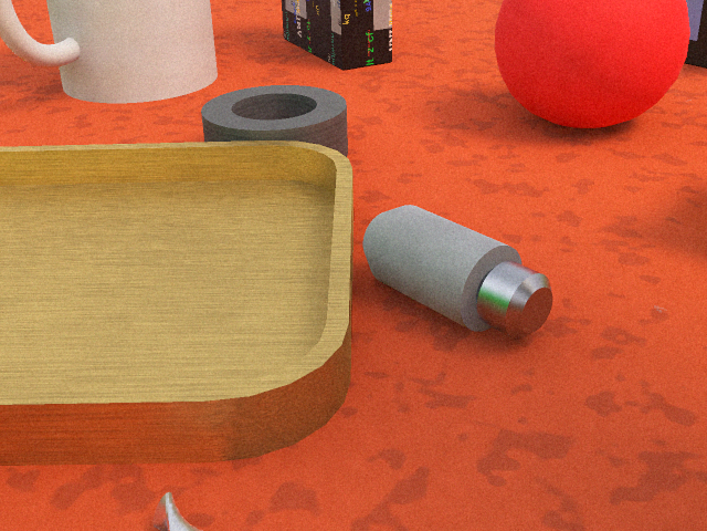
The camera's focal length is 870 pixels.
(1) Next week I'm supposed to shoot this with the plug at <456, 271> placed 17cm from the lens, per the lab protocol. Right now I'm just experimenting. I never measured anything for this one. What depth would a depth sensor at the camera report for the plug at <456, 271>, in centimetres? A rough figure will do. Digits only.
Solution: 21
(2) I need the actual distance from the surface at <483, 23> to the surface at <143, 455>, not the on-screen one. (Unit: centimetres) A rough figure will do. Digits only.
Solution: 40
